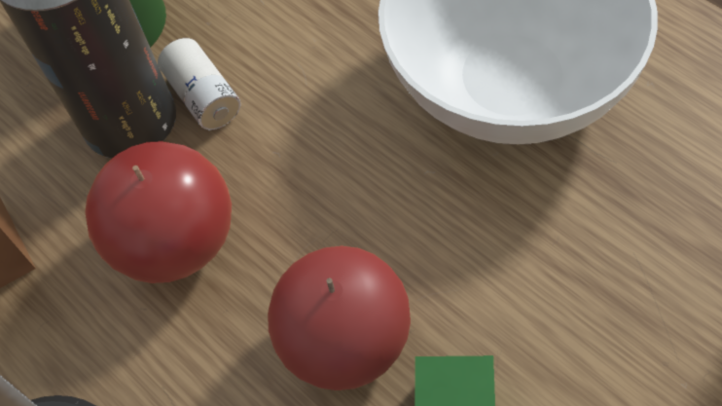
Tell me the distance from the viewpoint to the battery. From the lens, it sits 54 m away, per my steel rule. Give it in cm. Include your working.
54 m can't be right, so I'll go by the picture.
Physical size ~ 2.5 cm
Edges: (180, 97), (216, 70)
Apparent size = sqrt((216 - 180)**2 + (97 - 70)**2) = 45 px
Focal length ~ 970 px
Depth = focal length * physical size / apparent size = 970 * 2.5 / 45 = 53.9 cm
